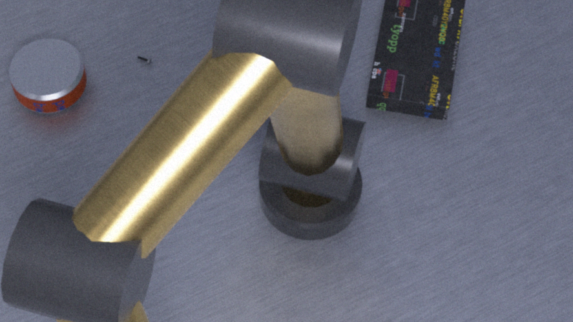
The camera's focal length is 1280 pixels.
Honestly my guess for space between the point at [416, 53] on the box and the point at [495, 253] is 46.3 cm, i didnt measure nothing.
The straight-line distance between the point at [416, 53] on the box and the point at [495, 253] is 25.1 cm.
